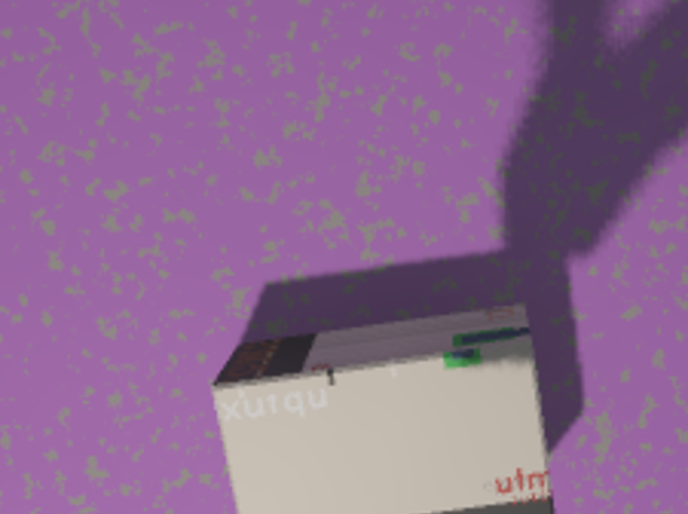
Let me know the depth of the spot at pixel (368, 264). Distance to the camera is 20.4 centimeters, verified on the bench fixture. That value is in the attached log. The camera is 20.4 centimeters from the spot at pixel (368, 264).
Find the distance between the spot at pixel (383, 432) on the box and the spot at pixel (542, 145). 6.7 centimeters
